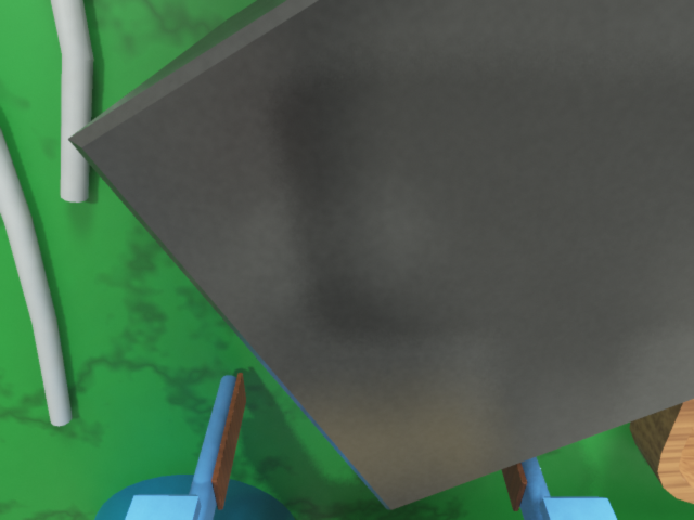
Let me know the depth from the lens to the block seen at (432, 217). about 4.6 cm
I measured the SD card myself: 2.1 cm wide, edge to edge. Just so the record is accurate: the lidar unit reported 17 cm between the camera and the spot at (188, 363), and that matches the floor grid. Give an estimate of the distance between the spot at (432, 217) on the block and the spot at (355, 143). about 1 cm
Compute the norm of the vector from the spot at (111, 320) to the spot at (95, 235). about 3 cm
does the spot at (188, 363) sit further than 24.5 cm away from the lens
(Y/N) N
